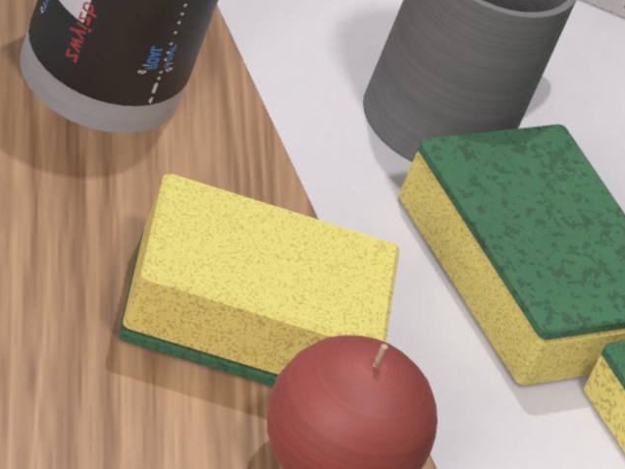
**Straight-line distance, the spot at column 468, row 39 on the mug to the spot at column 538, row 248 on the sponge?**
The direct distance between the spot at column 468, row 39 on the mug and the spot at column 538, row 248 on the sponge works out to 0.09 metres.

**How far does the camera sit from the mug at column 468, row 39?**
The distance from the camera to the mug at column 468, row 39 is 1.5 metres.

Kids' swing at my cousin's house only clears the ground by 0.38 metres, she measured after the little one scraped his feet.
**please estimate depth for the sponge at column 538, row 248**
In camera coordinates, the sponge at column 538, row 248 has a depth of 1.48 metres.

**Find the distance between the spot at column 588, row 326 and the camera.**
The depth of the spot at column 588, row 326 is 1.46 metres.

